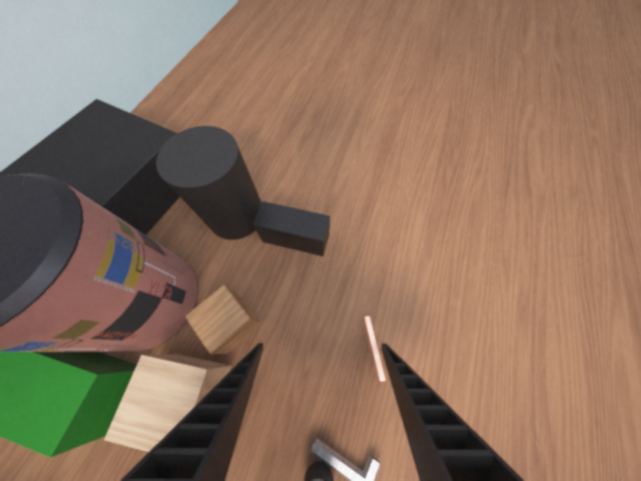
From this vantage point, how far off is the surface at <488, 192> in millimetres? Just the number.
230
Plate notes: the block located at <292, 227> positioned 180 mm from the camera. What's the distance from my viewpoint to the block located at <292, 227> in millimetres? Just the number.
180
